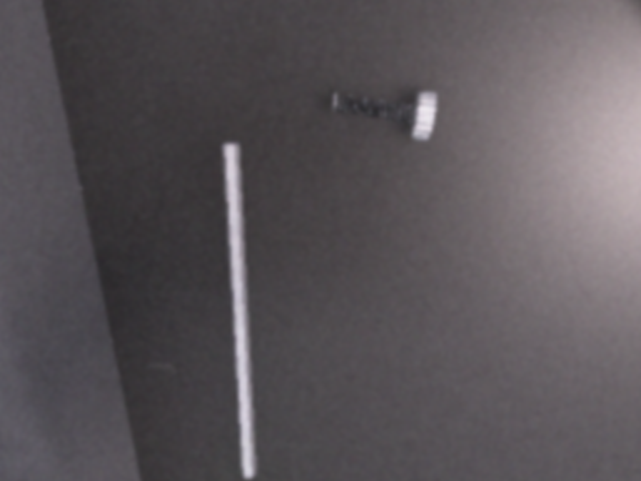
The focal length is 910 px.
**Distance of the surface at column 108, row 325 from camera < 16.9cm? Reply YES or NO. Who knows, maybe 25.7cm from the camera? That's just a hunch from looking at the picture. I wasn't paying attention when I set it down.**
NO.

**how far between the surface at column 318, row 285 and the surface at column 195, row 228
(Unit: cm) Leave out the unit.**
3

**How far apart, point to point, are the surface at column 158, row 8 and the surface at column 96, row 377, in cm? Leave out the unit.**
7.9

